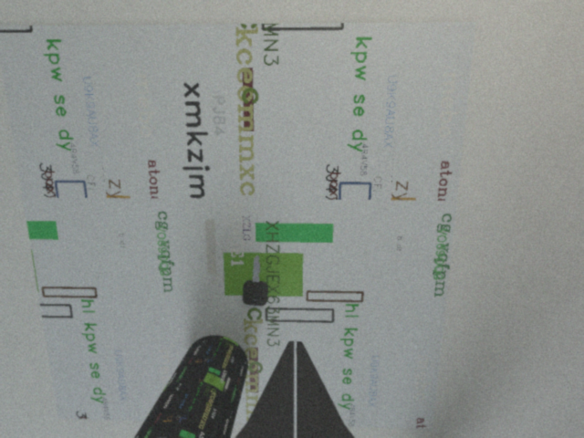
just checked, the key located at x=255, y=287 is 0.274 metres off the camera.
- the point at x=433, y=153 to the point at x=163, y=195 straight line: 0.246 metres
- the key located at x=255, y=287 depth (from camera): 0.274 metres
